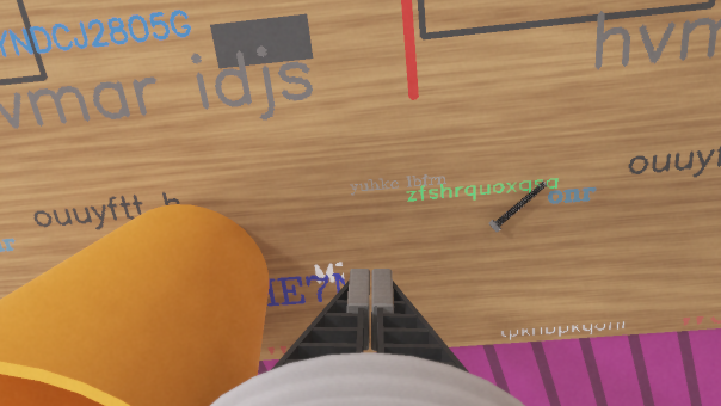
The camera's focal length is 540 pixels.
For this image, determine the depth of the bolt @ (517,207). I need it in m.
The bolt @ (517,207) sits about 0.201 m away.
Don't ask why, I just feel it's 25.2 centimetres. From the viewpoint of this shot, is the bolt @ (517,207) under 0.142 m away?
No.
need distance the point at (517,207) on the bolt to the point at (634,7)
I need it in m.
About 0.077 m apart.
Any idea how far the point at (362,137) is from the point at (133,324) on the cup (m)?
Just about 0.102 m.
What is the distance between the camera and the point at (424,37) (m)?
It's about 0.183 m away.
